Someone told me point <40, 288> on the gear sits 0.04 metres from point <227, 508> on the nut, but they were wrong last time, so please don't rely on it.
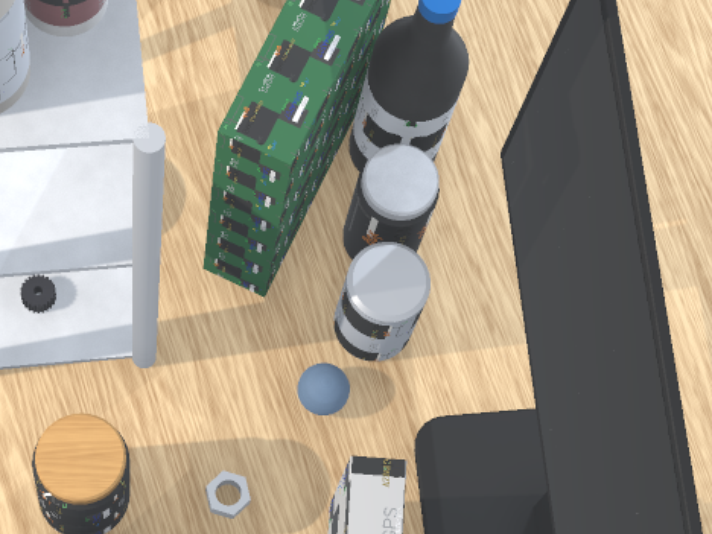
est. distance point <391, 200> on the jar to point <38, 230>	0.29 metres.
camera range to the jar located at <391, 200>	1.62 metres.
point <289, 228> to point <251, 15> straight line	0.24 metres.
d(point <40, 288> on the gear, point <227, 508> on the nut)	0.24 metres.
